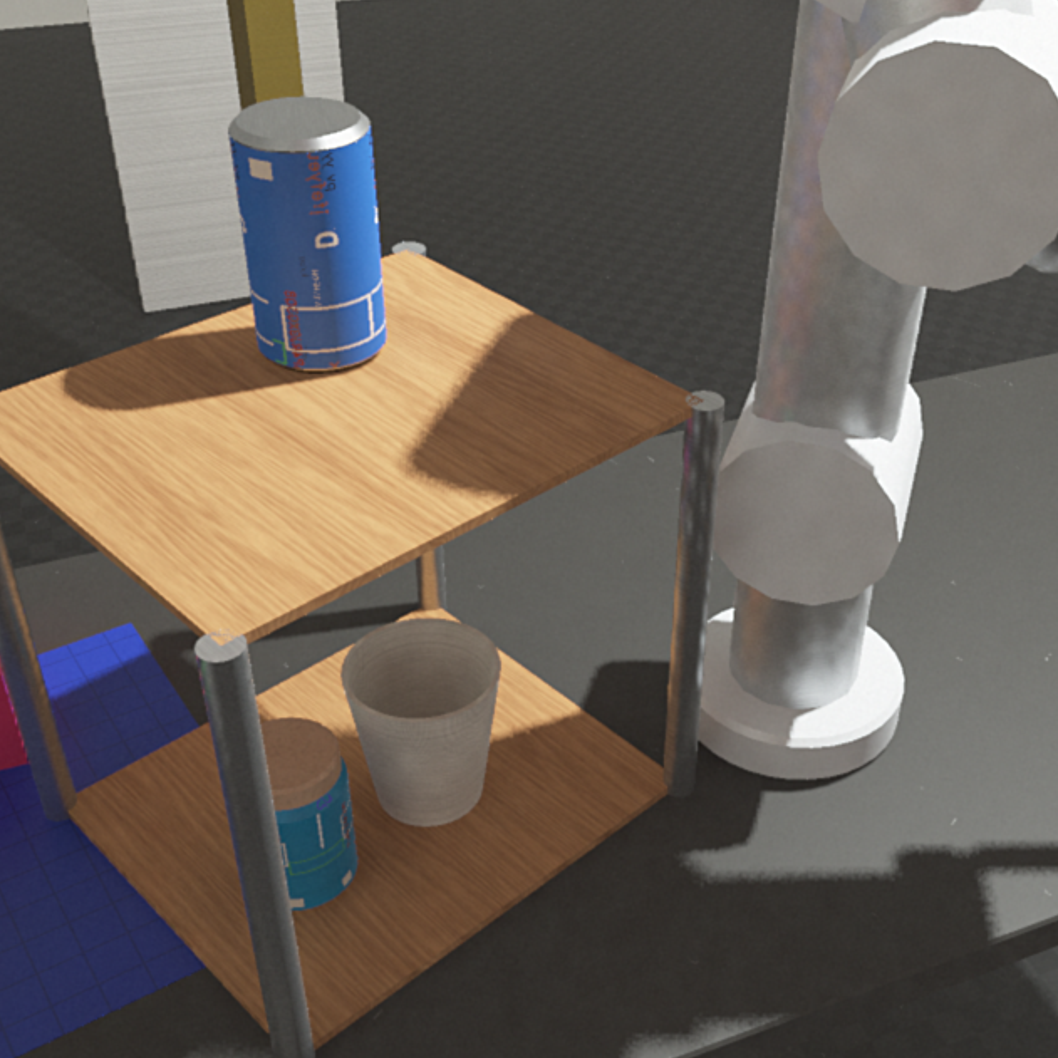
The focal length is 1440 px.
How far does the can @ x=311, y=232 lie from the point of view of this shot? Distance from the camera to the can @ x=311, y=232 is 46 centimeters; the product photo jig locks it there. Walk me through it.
Depth = 46.0 cm (given)
So the depth is 46.0 cm.
